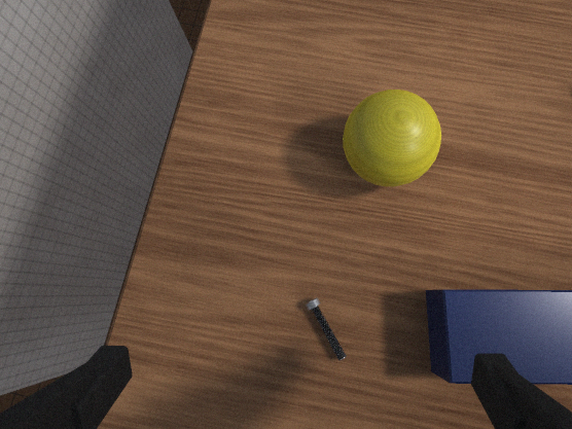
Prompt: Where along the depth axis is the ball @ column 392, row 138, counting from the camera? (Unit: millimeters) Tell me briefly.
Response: That's 133 mm.

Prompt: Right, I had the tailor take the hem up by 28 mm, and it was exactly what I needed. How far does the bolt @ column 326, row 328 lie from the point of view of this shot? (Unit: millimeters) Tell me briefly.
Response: 152 mm from the camera.

